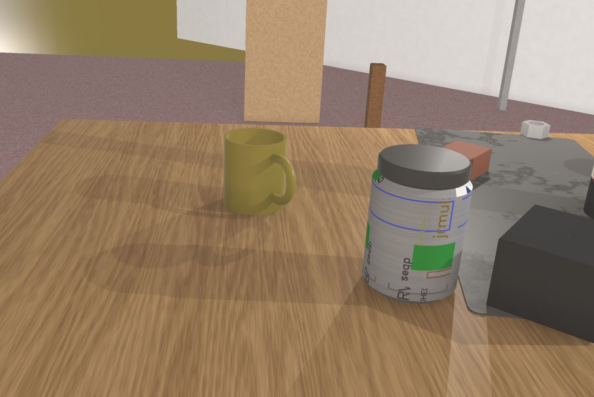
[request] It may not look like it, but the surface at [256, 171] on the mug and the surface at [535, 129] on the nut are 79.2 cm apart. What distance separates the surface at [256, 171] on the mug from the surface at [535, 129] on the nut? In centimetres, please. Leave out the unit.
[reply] 79.2
